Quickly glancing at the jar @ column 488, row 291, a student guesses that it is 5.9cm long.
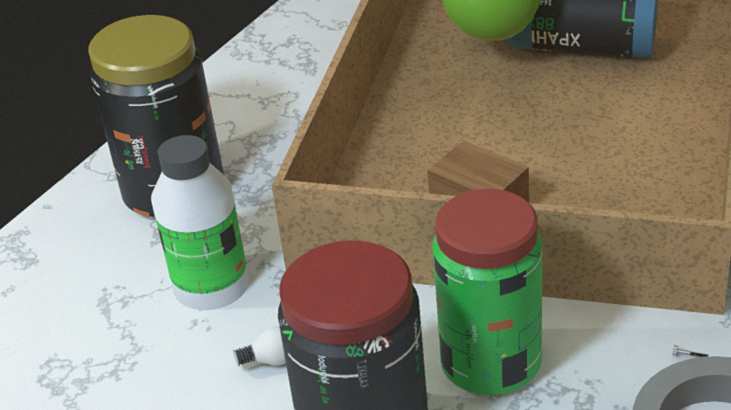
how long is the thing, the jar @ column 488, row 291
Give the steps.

Distance from the camera ≈ 82.0 cm
Opposite edges: (487, 189), (487, 394)
Size in the image = 394 − 189 = 205 px
Focal length ≈ 1360 px
Actual size = distance from the camera × size in the image / focal length = 82.0 × 205 / 1360 = 12.4 cm
